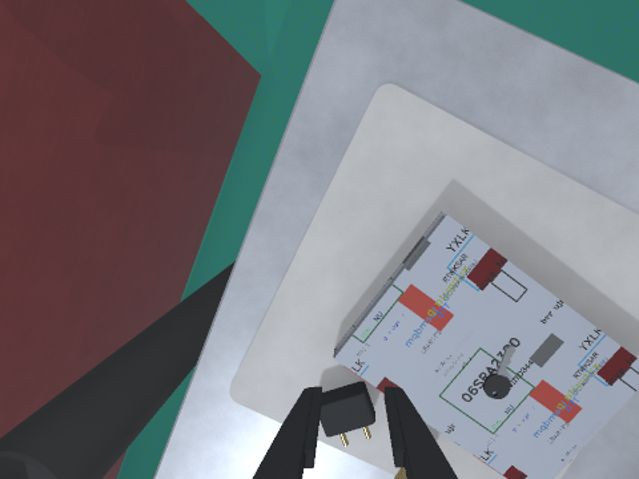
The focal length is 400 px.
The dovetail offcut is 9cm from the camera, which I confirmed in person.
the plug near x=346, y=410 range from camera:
30cm
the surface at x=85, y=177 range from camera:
61cm
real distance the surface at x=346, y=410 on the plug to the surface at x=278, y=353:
7cm
